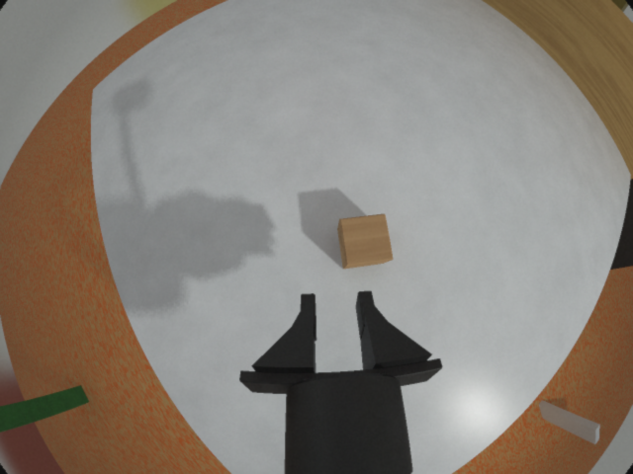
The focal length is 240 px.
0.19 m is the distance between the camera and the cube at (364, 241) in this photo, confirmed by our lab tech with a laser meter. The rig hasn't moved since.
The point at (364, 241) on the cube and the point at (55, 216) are 2.68 m apart.
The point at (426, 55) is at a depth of 0.28 m.
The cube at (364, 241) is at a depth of 0.19 m.
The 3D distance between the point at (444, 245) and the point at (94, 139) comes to 0.57 m.
